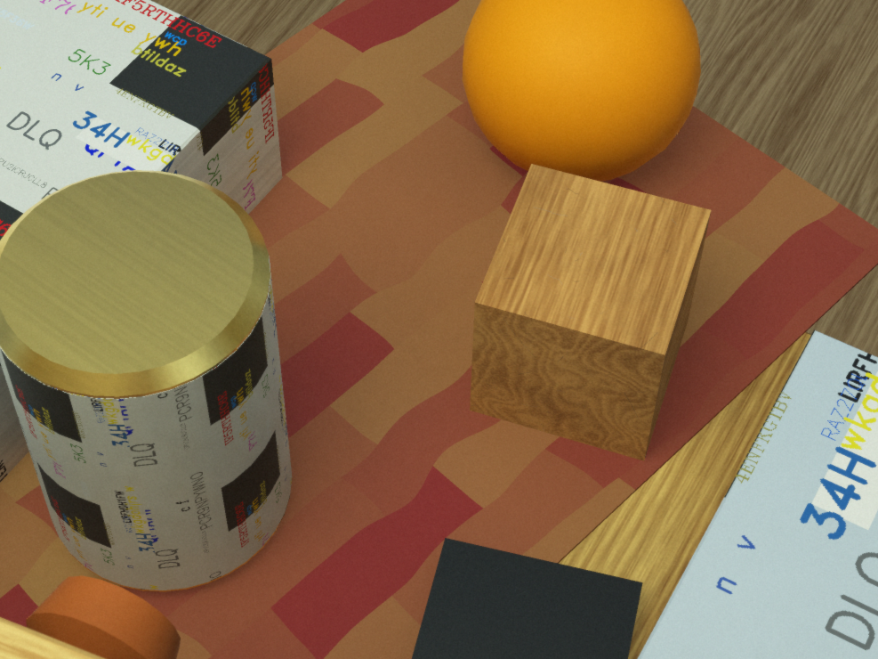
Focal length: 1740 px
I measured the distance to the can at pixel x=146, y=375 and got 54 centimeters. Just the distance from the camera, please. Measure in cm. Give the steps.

Depth ~ 54.0 cm (given)
So the depth is 54.0 cm.
